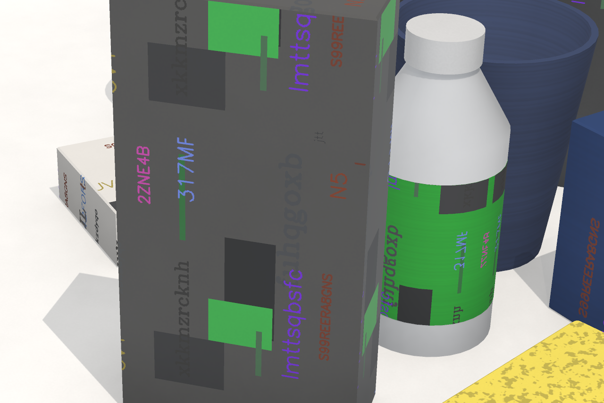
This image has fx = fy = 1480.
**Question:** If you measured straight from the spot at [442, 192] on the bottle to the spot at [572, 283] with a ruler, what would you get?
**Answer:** 8.8 cm.

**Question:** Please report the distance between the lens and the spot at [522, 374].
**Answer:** 53.9 cm.

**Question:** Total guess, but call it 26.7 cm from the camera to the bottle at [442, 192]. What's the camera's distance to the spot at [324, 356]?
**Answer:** 52.4 cm.

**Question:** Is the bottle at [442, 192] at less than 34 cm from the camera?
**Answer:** Nope.

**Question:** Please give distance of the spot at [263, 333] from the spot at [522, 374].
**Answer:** 9.6 cm.

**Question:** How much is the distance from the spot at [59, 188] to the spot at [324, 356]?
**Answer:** 22.5 cm.

